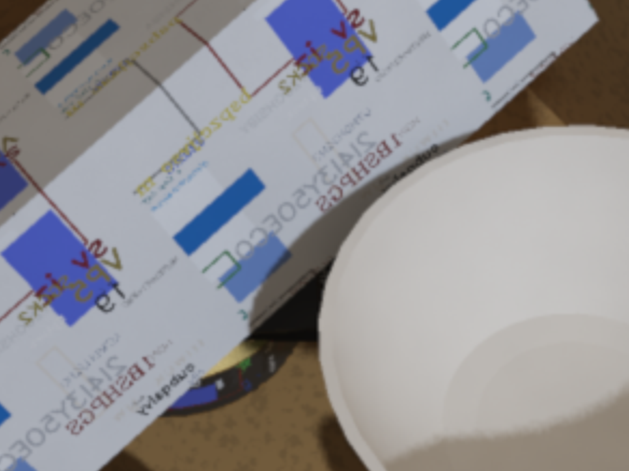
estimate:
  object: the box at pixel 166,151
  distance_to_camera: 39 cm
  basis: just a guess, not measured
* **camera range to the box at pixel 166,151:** 44 cm.
